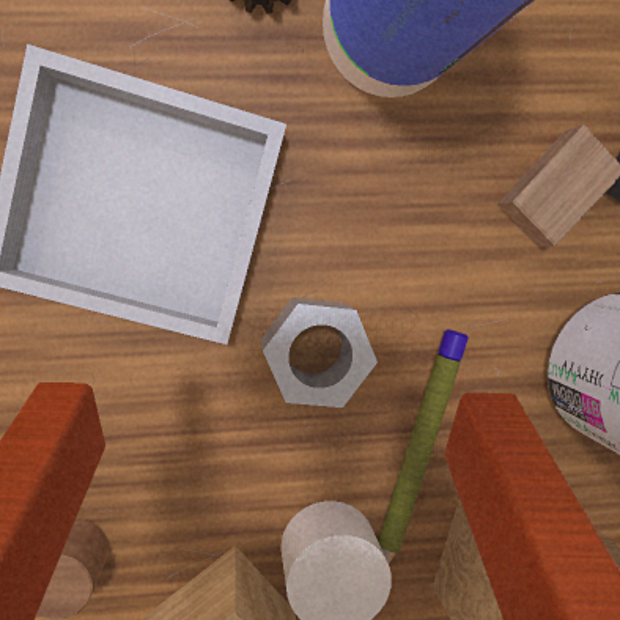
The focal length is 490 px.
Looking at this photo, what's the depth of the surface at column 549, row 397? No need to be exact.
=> 23 centimeters
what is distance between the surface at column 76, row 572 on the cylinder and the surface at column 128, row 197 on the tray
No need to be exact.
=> 14 centimeters
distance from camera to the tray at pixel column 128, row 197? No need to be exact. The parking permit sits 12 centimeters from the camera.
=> 18 centimeters
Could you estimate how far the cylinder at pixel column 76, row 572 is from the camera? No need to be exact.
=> 18 centimeters
